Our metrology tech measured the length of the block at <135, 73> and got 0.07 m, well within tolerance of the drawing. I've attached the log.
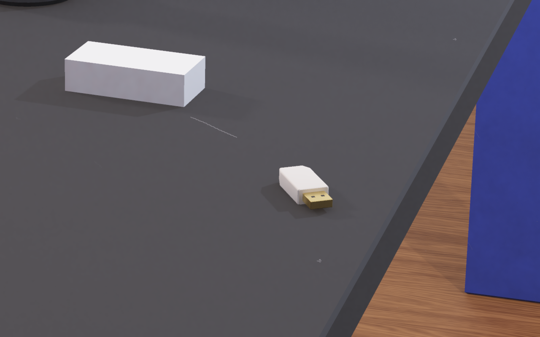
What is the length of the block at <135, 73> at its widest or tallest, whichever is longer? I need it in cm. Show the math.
Physical size = 7.0 cm, as given
No estimate is needed, so the answer is 7.0 cm.
